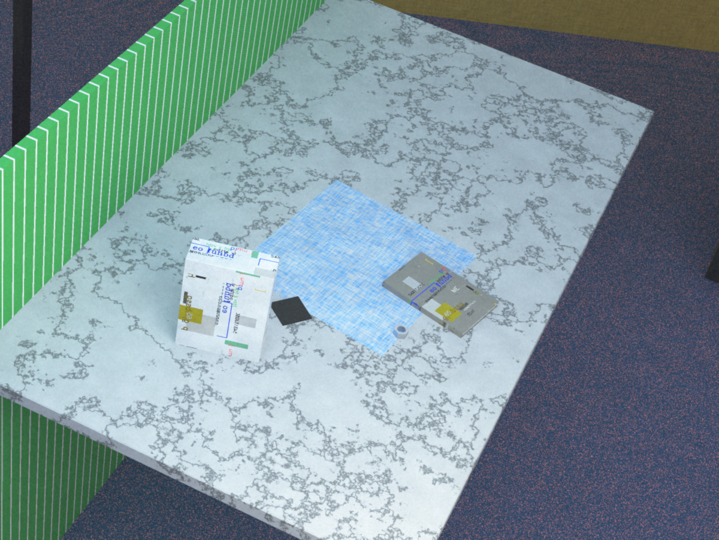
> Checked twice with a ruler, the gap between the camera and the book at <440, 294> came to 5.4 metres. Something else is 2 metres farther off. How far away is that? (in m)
7.4
